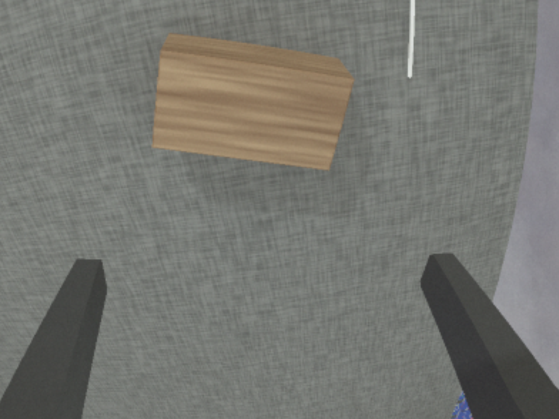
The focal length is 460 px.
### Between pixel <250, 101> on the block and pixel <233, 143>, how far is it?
0.028 m

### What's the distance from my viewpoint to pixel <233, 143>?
0.27 m

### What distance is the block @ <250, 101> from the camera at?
0.256 m

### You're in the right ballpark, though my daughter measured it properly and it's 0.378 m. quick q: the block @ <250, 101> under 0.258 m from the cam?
no

